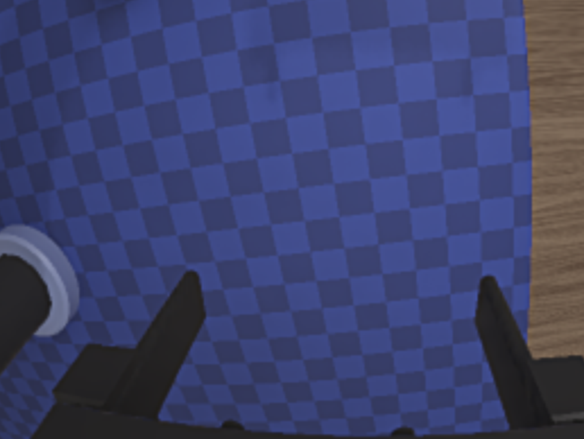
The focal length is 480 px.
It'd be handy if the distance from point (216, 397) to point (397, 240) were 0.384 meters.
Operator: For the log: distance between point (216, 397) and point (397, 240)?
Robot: approximately 0.199 meters
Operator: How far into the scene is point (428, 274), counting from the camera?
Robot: approximately 0.303 meters
